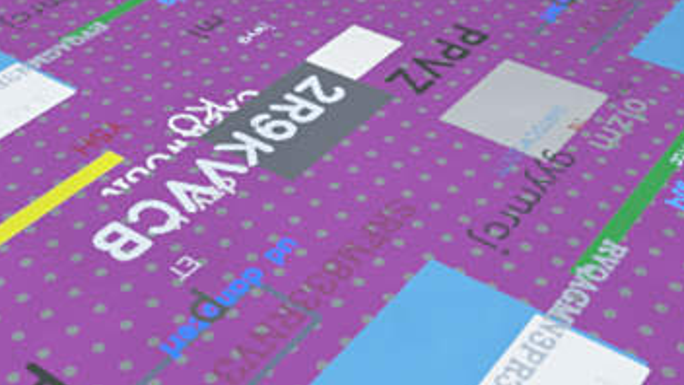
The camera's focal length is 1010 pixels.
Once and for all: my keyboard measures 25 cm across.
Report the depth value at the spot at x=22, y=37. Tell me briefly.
Looks like 36.3 cm.
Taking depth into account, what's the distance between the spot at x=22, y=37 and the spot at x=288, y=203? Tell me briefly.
~13.6 cm
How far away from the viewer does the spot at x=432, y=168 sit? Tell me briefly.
30.6 cm from the camera.
